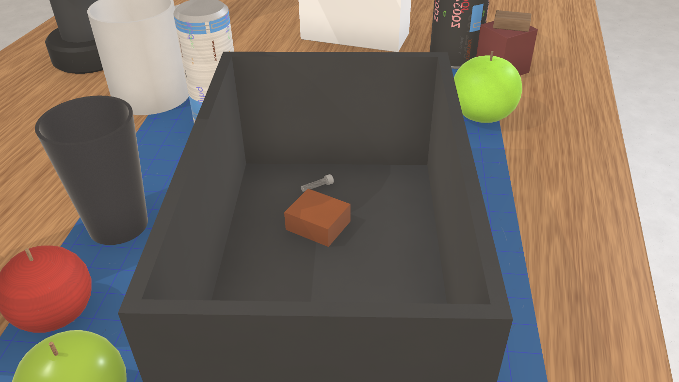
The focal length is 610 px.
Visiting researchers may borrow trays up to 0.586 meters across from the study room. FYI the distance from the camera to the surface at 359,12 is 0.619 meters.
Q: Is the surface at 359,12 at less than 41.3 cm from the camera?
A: No.
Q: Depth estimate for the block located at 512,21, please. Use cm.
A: It's 55.8 cm away.
